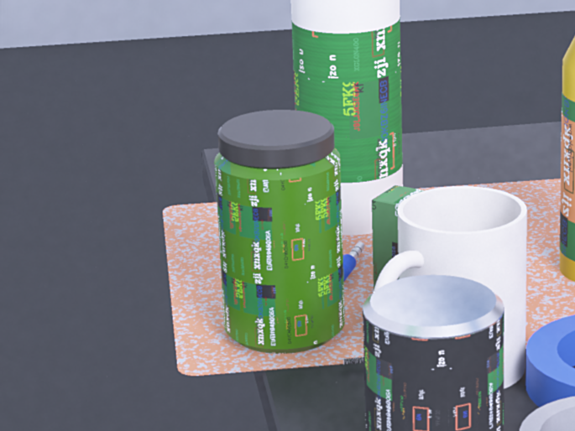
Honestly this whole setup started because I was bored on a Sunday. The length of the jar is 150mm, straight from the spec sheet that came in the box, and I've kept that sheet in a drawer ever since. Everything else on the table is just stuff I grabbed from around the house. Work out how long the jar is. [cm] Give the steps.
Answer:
Real size ≈ 15.0 cm (given)
There's nothing to calculate: the length is 15.0 cm.
